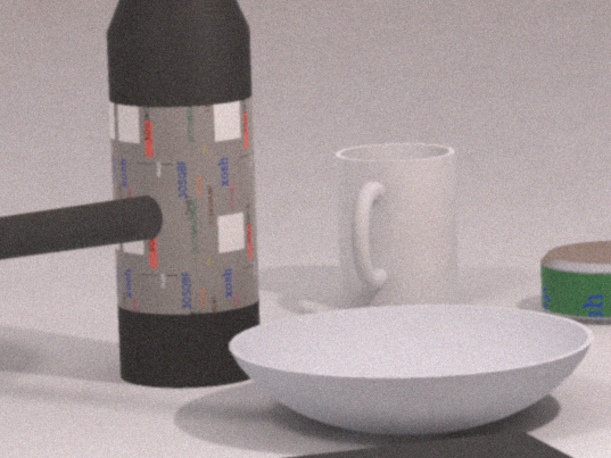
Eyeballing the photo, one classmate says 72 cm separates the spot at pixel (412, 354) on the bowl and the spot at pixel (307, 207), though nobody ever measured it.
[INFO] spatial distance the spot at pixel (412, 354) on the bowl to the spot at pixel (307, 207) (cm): 59
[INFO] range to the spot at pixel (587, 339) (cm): 185
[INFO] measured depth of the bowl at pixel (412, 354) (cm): 193
